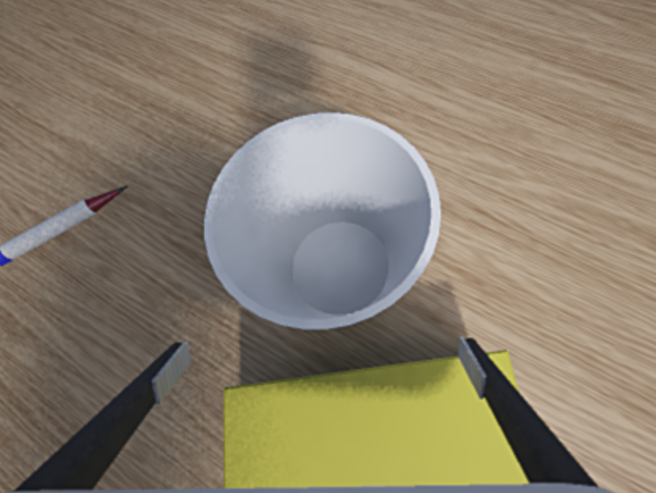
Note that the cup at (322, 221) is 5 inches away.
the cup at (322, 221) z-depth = 5 inches
